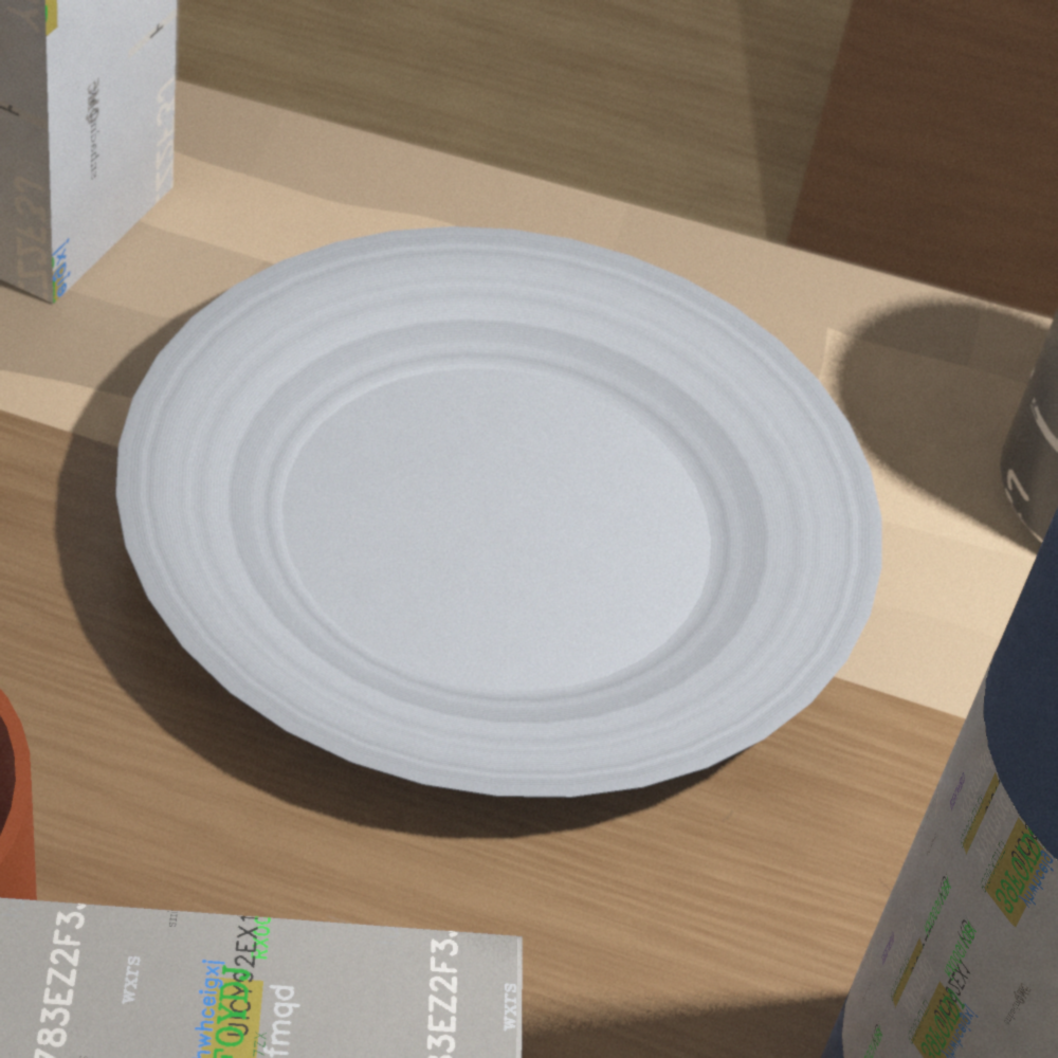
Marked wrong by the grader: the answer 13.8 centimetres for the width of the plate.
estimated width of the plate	20.5 centimetres
